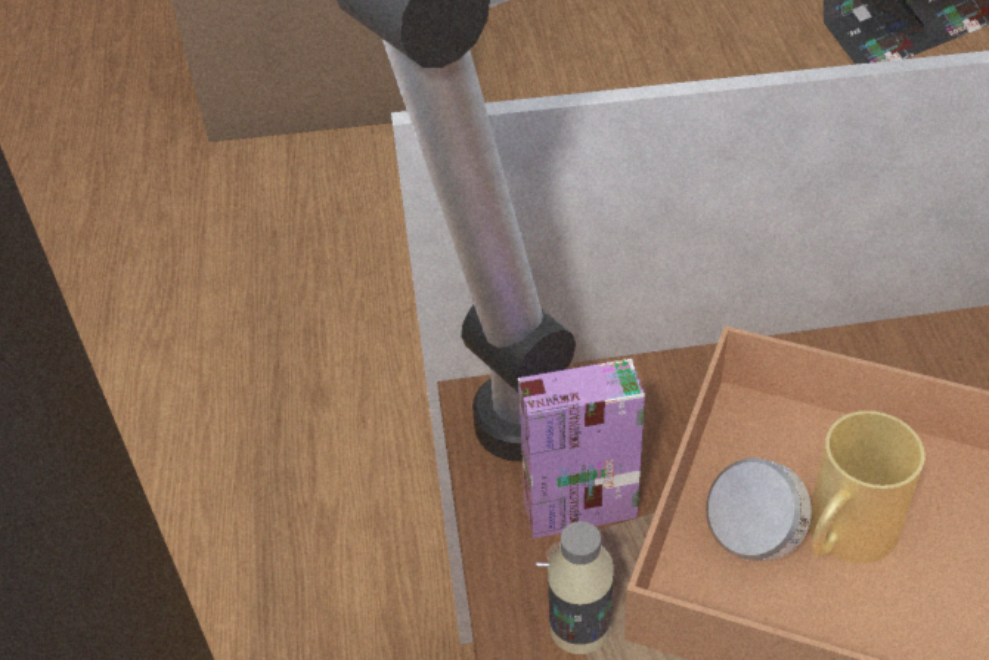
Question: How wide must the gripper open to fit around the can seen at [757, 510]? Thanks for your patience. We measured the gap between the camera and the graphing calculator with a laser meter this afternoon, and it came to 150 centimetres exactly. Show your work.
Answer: Depth ≈ 102.2 cm
Opposite edges: (706, 509), (811, 509)
Size in pixels = 811 - 706 = 105 px
Focal length ≈ 1220 px
Real size = depth * size in pixels / focal length = 102.2 * 105 / 1220 = 8.8 cm
